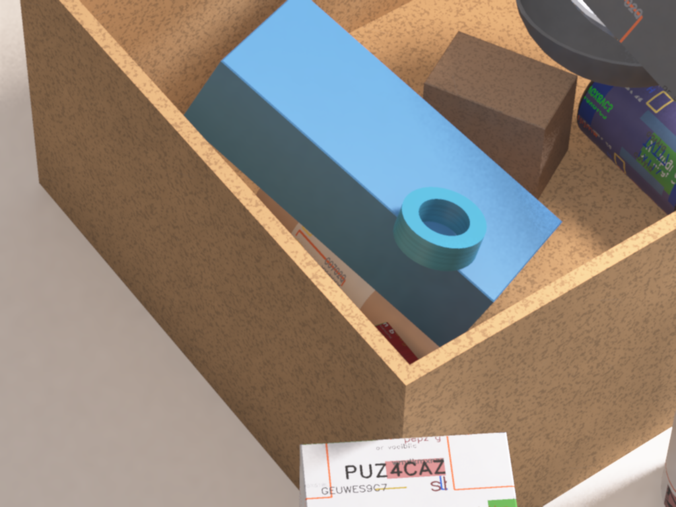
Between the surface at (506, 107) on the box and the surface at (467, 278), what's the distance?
around 0.18 metres
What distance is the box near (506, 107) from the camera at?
around 1.76 metres
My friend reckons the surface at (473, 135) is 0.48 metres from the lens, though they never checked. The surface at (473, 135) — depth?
around 1.79 metres
